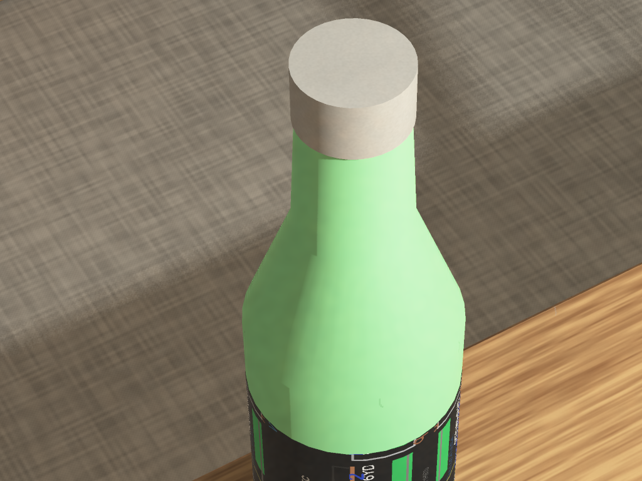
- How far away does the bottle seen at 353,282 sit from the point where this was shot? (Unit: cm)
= 47
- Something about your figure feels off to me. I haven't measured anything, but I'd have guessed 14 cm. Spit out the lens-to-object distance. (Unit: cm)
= 47
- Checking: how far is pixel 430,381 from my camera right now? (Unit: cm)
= 50
